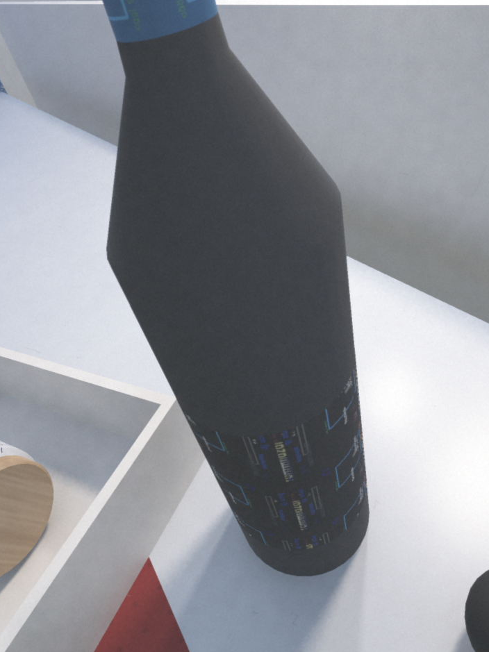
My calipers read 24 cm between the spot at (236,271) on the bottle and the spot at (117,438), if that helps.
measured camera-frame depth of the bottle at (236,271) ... 11.3 cm
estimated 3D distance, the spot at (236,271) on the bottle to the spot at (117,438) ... 24 cm
